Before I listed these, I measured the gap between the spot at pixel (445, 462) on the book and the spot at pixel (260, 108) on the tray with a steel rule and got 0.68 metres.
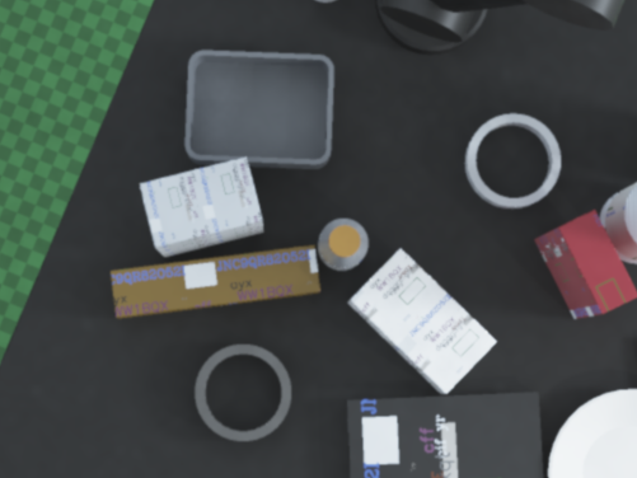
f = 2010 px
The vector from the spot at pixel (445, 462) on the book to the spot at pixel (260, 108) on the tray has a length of 0.68 metres.
